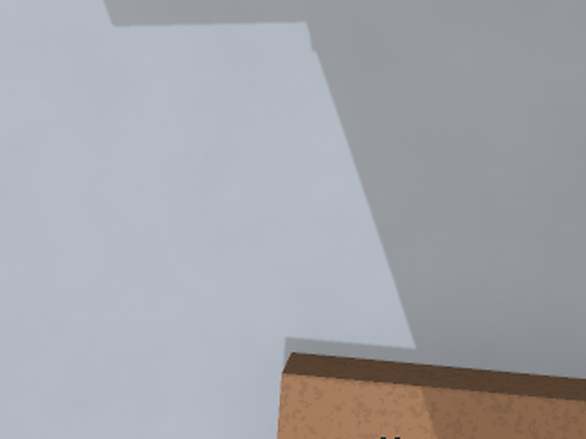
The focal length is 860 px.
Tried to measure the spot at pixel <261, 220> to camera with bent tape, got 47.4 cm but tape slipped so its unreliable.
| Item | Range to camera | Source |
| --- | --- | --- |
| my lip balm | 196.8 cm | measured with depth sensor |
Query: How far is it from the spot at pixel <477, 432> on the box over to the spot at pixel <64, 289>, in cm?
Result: About 16.7 cm.
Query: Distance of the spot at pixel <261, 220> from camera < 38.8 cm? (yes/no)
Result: Yes.
